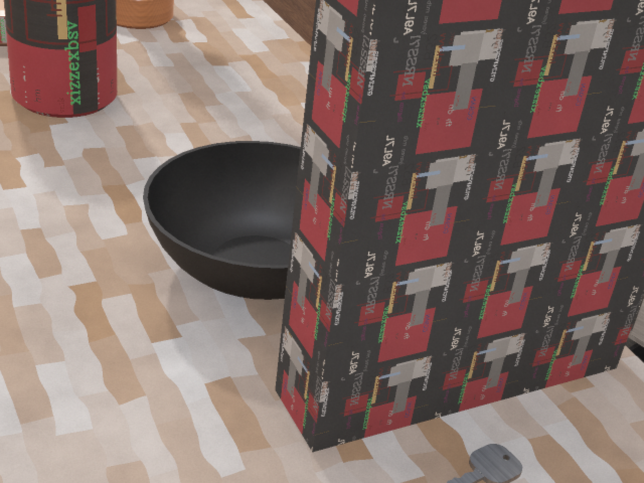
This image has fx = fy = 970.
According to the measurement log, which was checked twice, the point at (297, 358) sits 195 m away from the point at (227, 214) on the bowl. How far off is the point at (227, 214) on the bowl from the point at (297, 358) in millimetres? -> That 195 m doesn't fit this picture. I'd estimate 195mm.
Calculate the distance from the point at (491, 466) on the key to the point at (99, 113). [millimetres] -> 467mm
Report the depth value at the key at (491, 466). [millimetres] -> 527mm
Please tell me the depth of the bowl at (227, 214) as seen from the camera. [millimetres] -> 691mm
